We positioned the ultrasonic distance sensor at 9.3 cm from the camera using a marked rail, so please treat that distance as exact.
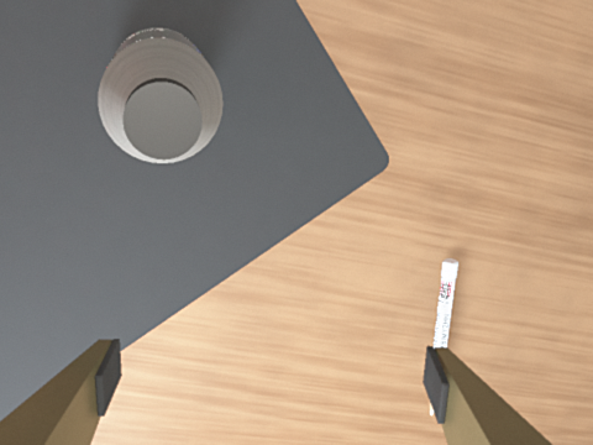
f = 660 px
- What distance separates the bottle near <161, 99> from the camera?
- It's 24.8 cm away.
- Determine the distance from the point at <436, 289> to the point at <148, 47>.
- My estimate is 27.9 cm.
